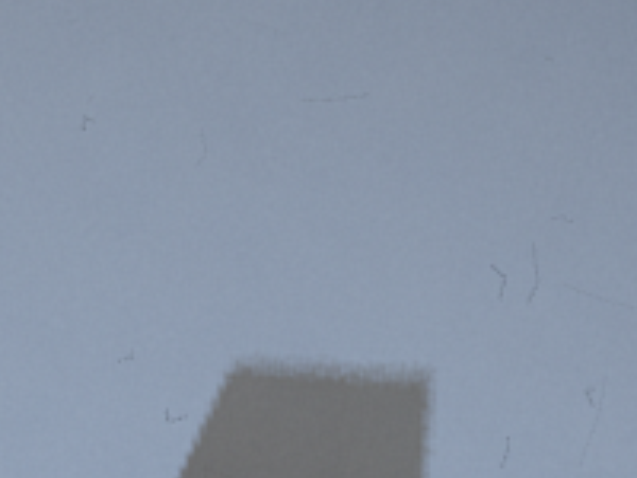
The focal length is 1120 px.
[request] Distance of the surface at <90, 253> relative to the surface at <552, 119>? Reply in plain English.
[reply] 115 millimeters or so.
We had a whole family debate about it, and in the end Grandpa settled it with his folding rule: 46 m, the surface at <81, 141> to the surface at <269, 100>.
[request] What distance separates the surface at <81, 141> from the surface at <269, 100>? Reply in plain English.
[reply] About 46 millimeters, going by the photo. Is 46 m a typo?
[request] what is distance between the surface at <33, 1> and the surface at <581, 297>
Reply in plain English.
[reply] The distance is about 162 millimeters.
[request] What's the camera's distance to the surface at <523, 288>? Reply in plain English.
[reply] That's 250 millimeters.
